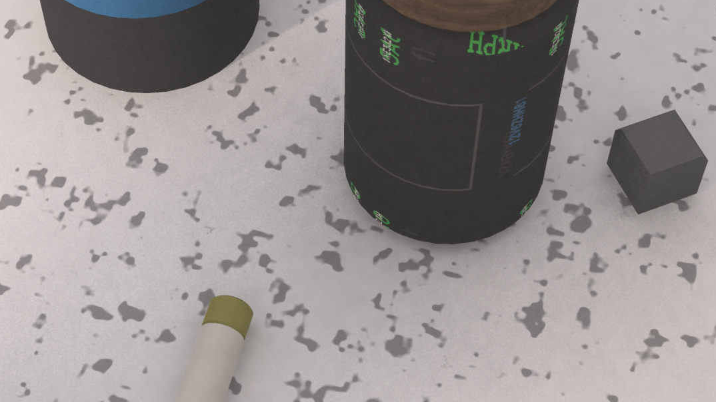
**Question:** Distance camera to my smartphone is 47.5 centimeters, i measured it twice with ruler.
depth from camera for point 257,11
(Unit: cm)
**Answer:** Estimated at 56.2 centimeters.

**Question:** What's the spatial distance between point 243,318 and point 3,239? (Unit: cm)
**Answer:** The distance is about 8.7 centimeters.

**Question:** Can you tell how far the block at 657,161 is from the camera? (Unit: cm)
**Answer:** Close to 50.8 centimeters.

